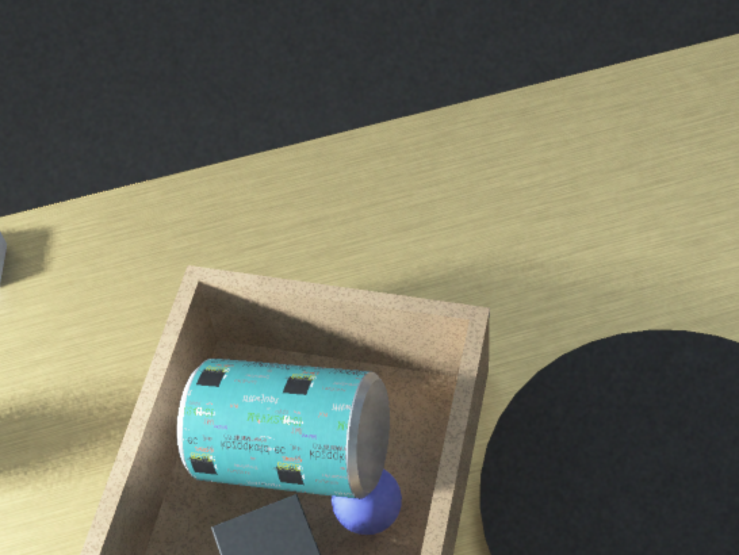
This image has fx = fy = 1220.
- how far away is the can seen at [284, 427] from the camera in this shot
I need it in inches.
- 26.9 inches
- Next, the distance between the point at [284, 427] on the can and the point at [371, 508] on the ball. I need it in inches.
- 3.3 inches
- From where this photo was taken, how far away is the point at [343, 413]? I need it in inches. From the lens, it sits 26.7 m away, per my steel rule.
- I think there's been a mix-up: it looks like 26.7 inches, not 26.7 m.
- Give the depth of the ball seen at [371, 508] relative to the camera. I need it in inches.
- 28.6 inches
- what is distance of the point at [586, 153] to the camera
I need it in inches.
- 36.5 inches
